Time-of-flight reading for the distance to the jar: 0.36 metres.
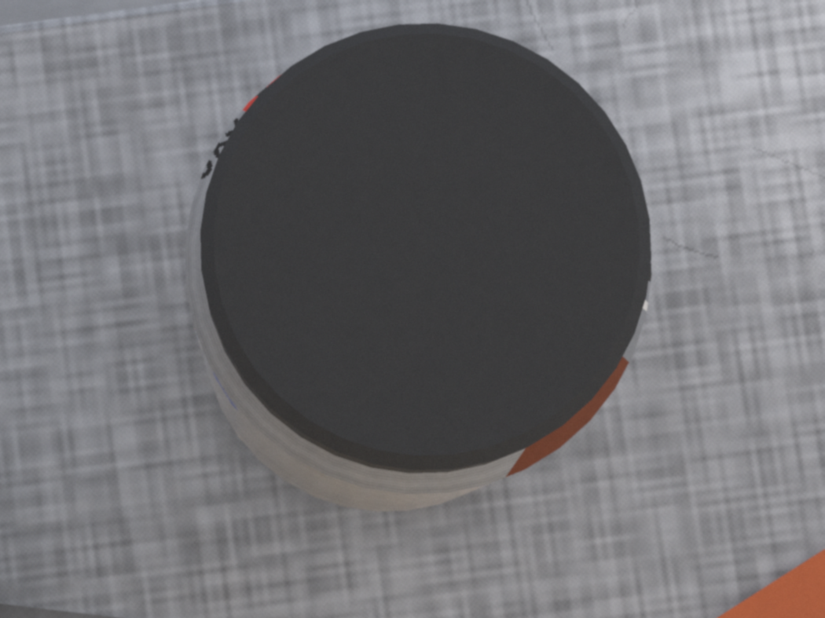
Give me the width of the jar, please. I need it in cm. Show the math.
Distance = 36.0 cm (given)
Opposite edges: (200, 347), (637, 173)
Size in pixels = √((637 - 200)² + (347 - 173)²) = 470 px
Focal length ≈ 2400 px
Actual size = distance × size in pixels / focal length = 36.0 × 470 / 2400 = 7.0 cm
